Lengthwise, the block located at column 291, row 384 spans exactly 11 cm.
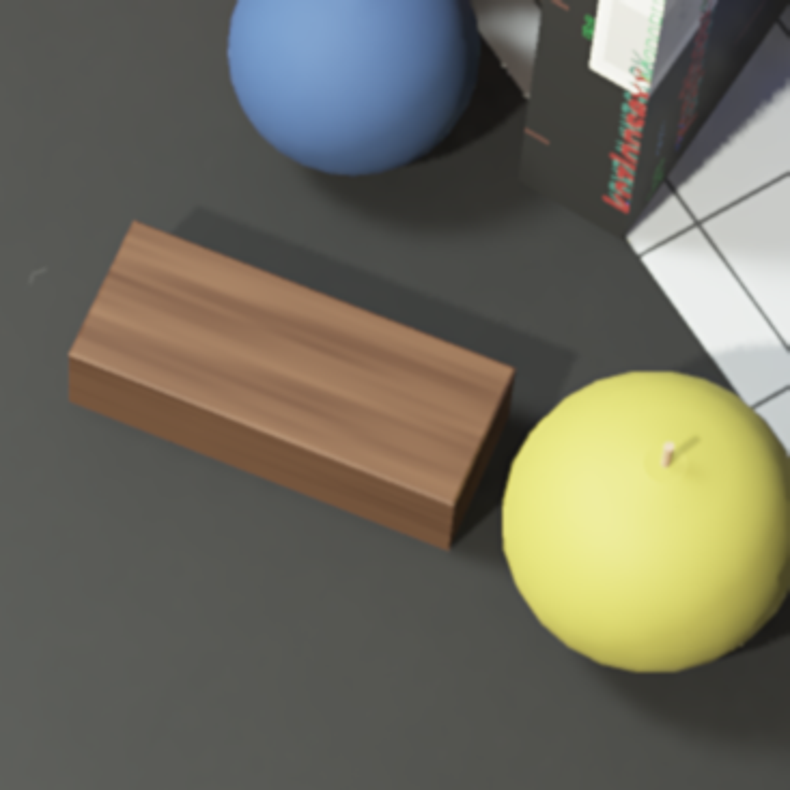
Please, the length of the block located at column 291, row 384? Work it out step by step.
True span = 11.0 cm (from the question)
Answer: 11.0 cm
